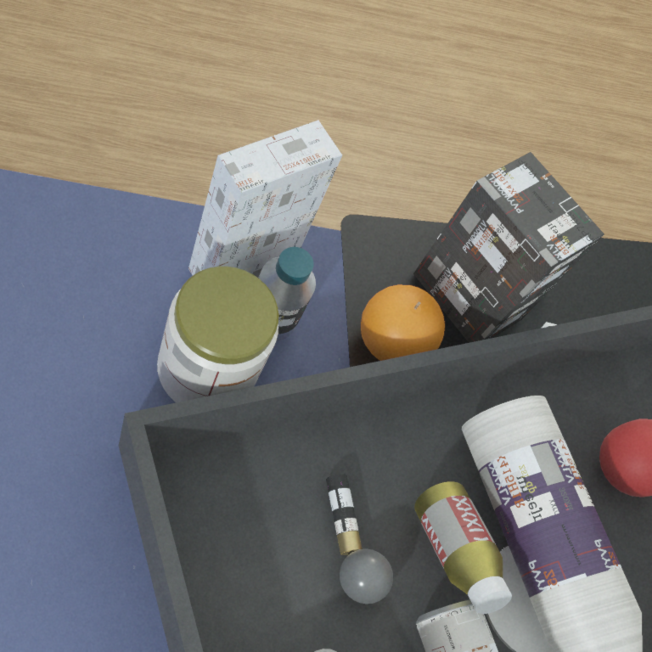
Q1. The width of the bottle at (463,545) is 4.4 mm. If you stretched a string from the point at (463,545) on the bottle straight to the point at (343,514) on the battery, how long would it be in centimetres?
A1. 10.1 cm

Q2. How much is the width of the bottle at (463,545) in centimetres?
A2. That 4.4 mm doesn't fit this picture. I'd estimate 4.4 cm.

